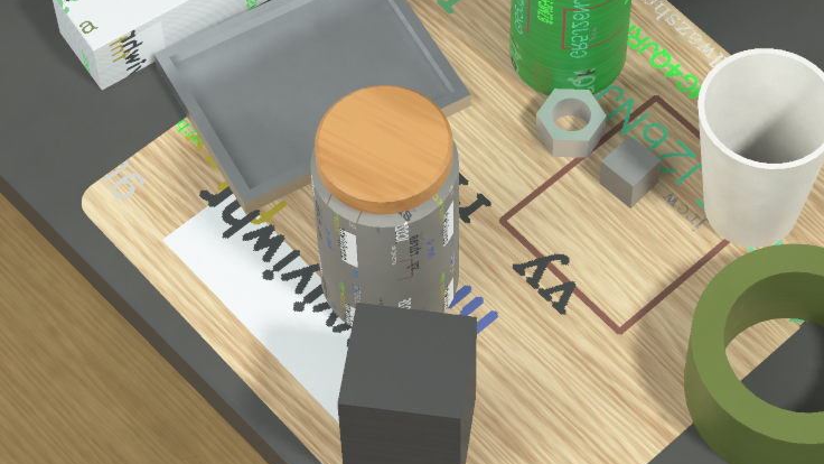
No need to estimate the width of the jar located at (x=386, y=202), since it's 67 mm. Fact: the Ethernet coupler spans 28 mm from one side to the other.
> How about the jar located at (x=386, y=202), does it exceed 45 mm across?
Yep
